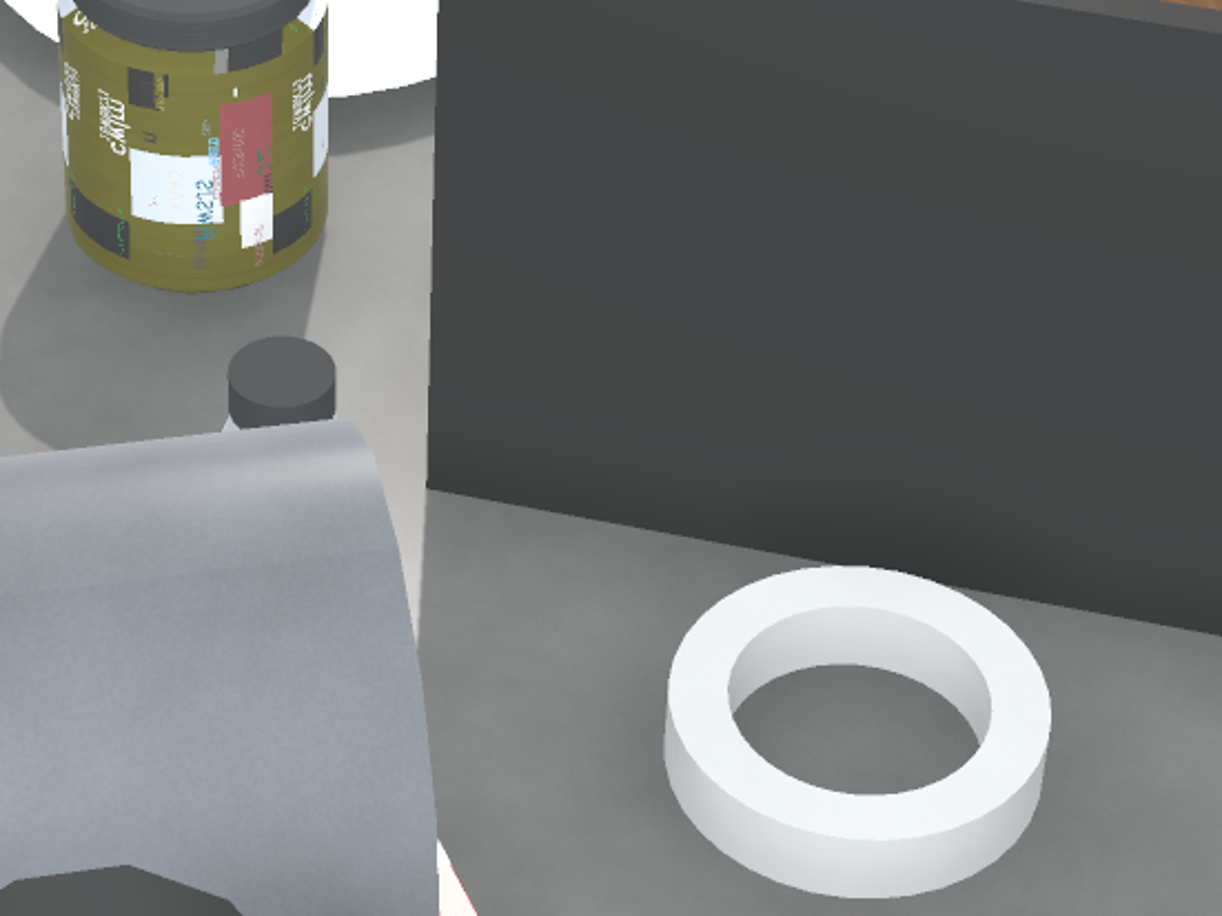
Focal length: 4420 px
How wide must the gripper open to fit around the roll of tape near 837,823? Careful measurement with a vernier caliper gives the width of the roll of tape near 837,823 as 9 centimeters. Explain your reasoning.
Actual size ≈ 9.0 cm (given)
Answer: 9.0 cm
